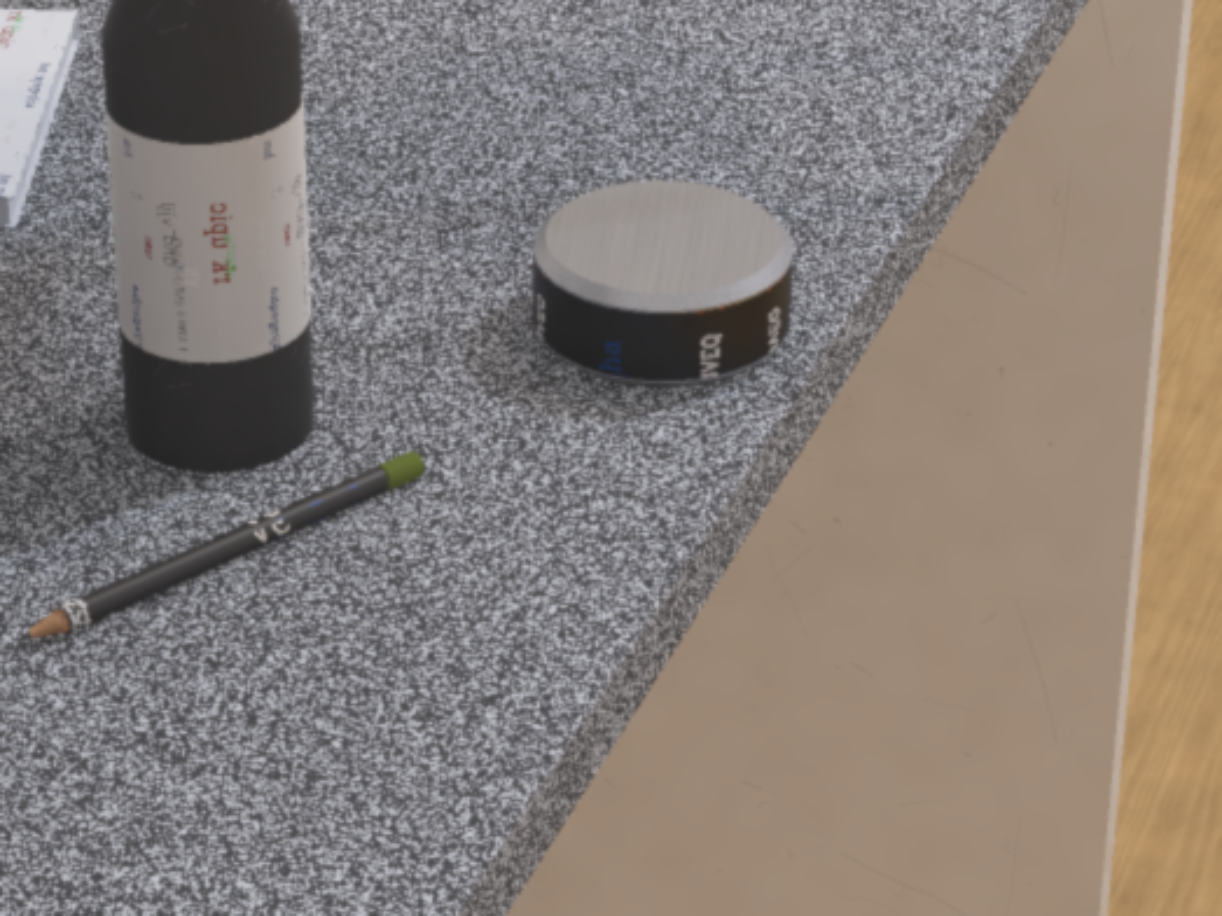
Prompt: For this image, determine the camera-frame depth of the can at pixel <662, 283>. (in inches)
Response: 49 inches.

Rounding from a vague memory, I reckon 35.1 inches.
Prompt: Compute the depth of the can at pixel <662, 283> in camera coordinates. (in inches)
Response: 49 inches.

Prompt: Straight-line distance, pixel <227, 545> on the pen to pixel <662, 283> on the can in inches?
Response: 6.9 inches.

